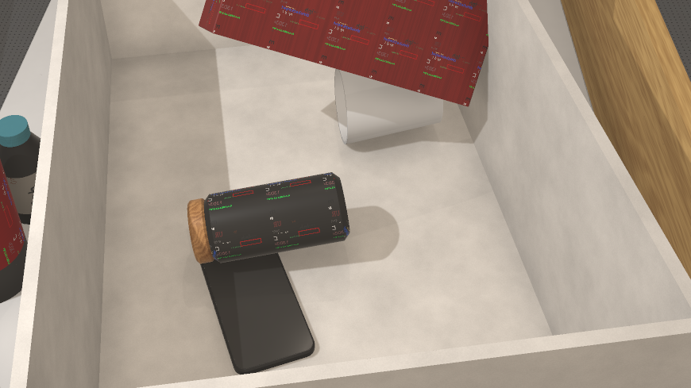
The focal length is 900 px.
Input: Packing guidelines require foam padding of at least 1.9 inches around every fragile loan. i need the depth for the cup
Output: roughly 35.5 inches
